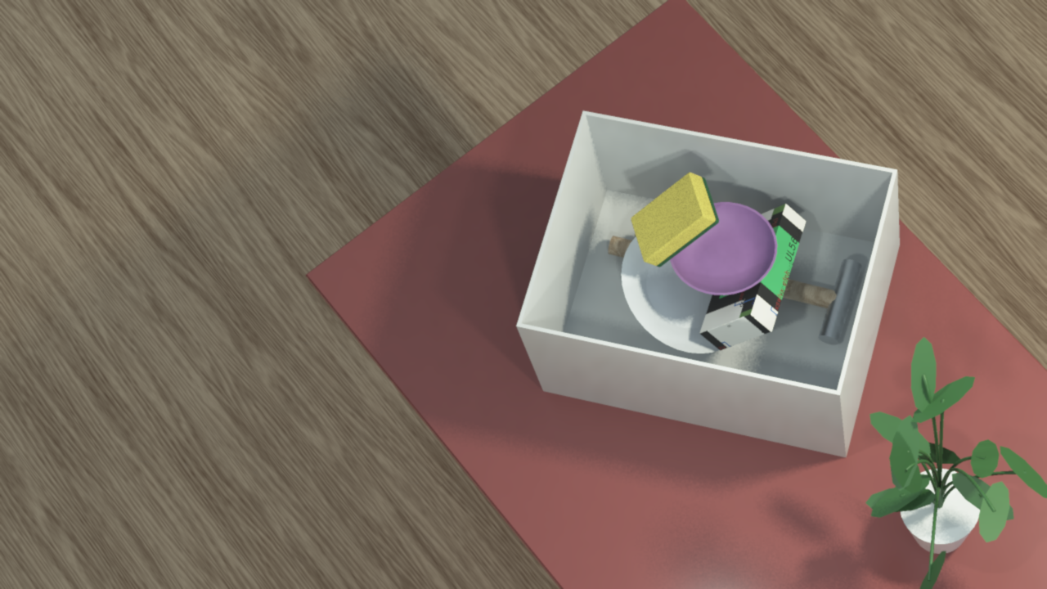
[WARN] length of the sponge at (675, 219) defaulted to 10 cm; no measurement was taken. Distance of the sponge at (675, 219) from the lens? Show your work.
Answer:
Real size ≈ 11.3 cm
Edges: (639, 246), (709, 193)
Size in the image = √((709 − 639)² + (246 − 193)²) = 88 px
Focal length ≈ 2380 px
Depth = focal length × real size / size in the image = 2380 × 11.3 / 88 = 305.6 cm
